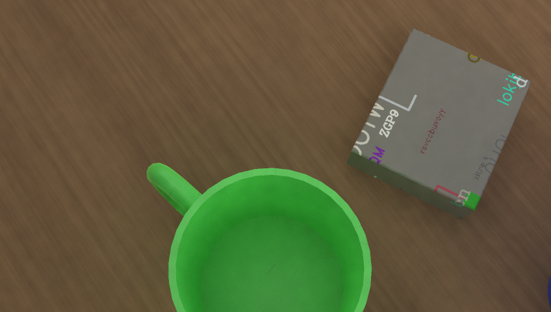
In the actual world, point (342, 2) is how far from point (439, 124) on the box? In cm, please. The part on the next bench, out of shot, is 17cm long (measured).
10.3 centimeters
